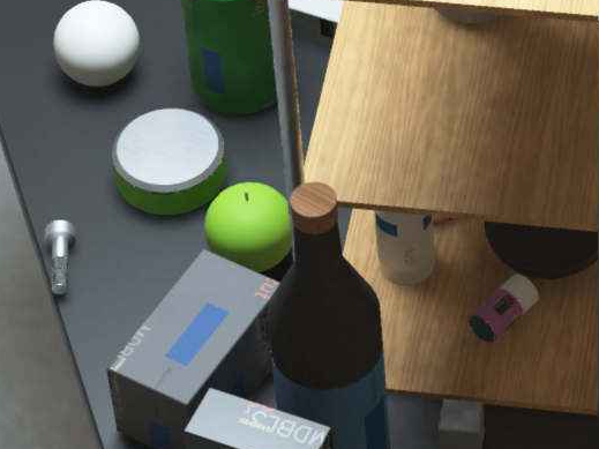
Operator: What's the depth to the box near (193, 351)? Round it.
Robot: 2.5 meters
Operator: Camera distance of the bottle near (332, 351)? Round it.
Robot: 2.3 meters
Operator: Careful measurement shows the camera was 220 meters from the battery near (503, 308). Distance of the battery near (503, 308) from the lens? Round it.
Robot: I think there's been a mix-up: it looks like 2.5 meters, not 220 meters.
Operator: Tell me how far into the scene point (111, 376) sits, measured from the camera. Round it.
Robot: 2.5 meters
